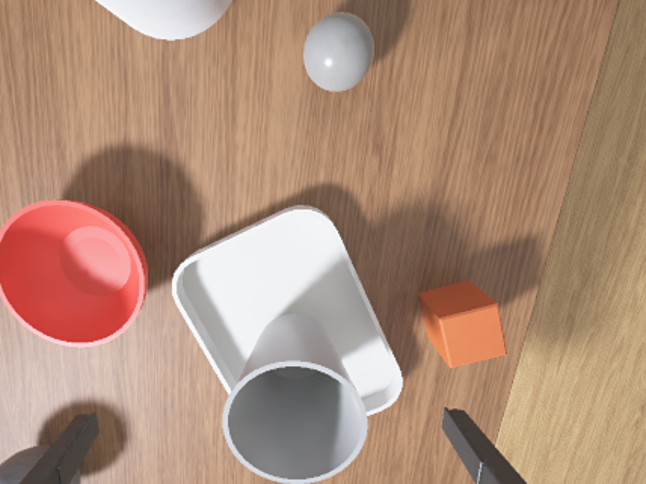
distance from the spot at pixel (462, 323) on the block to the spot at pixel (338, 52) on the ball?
Roughly 171 mm.
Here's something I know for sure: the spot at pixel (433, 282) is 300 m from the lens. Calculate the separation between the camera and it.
About 295 mm, going by the photo. Is 300 m a typo?
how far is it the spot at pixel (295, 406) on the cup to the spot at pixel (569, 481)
Roughly 1221 mm.
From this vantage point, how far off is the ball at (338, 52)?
Roughly 219 mm.
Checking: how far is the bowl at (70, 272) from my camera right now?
Roughly 268 mm.
